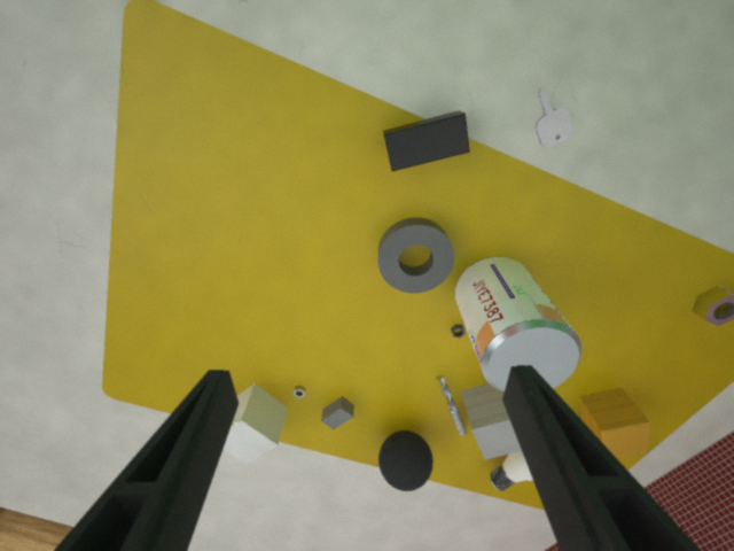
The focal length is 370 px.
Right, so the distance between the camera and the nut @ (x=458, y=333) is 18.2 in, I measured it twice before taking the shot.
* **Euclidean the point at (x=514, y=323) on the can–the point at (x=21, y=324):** 23 in
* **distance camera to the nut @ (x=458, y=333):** 18.2 in
